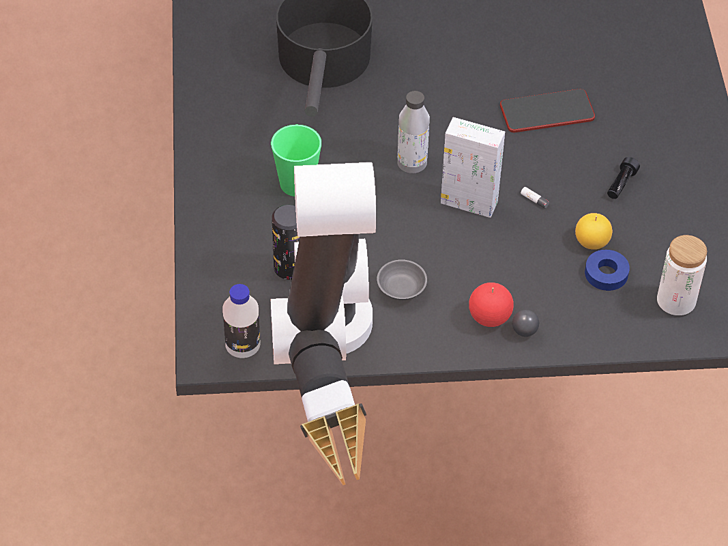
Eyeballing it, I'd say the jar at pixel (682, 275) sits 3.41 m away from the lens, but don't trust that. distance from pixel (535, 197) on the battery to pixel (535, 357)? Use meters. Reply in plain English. Close to 0.32 m.
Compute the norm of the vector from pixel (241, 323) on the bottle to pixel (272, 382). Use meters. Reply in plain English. Around 0.12 m, point to point.
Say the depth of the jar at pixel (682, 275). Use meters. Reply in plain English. Estimated at 2.9 m.
